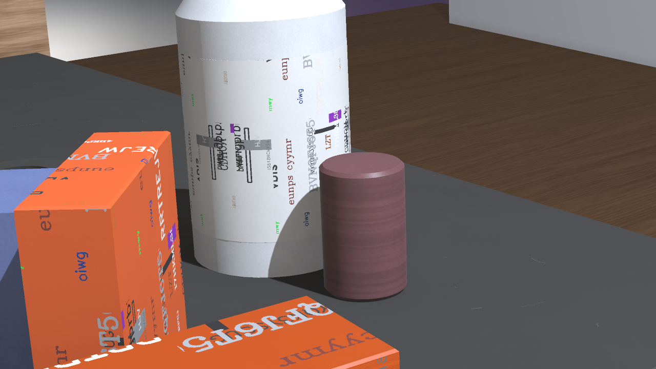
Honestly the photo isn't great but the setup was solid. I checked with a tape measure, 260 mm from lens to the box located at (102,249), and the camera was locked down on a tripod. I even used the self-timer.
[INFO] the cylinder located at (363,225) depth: 352 mm
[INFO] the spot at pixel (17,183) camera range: 328 mm
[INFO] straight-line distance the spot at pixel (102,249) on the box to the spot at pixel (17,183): 80 mm
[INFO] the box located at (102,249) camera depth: 260 mm
